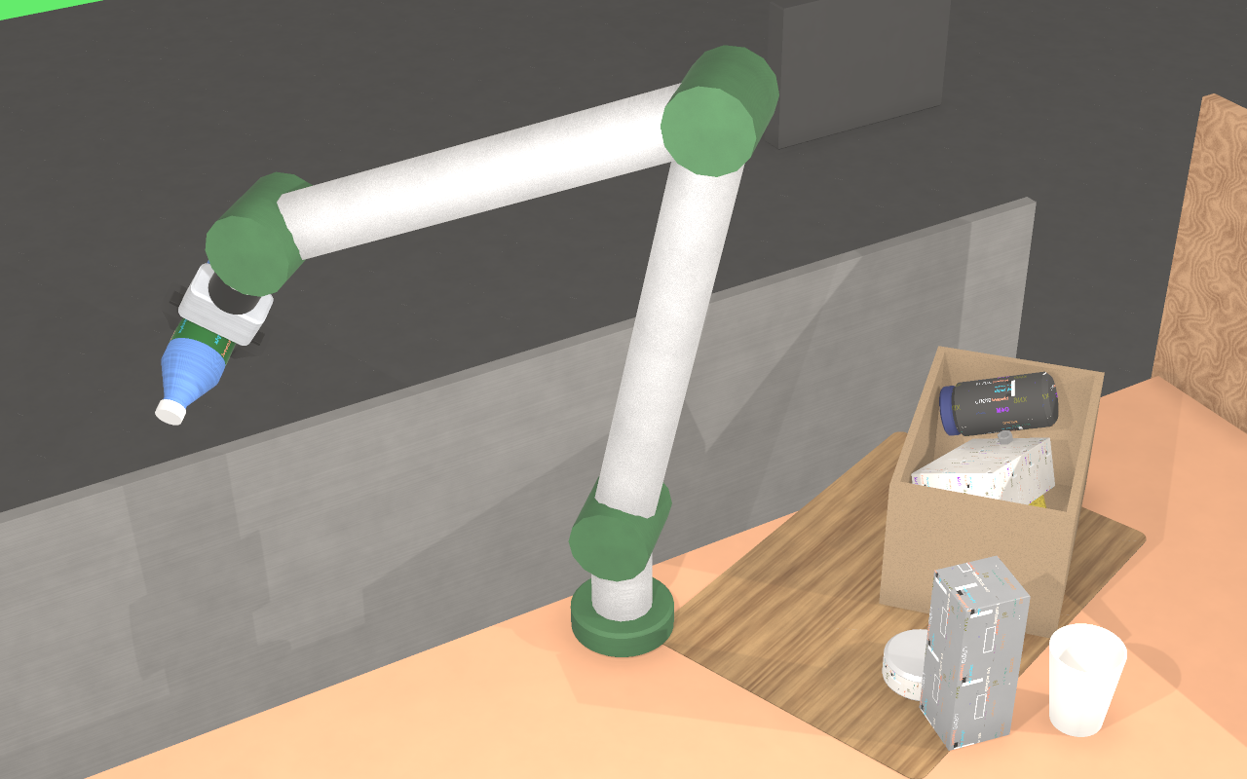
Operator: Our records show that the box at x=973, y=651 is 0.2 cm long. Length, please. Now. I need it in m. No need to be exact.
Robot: 0.2 cm can't be right. It looks like about 0.2 meters.
